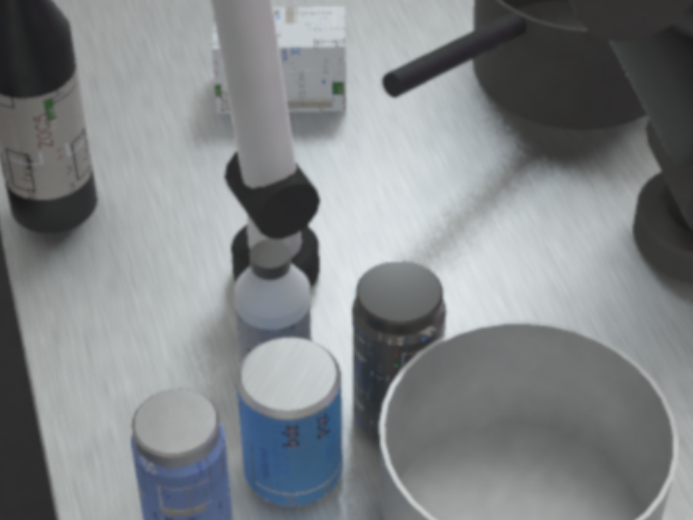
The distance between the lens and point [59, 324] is 132.3 cm.
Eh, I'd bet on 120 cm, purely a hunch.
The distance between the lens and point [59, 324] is 132.3 cm.
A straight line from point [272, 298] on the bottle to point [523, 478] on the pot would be 22.9 cm long.
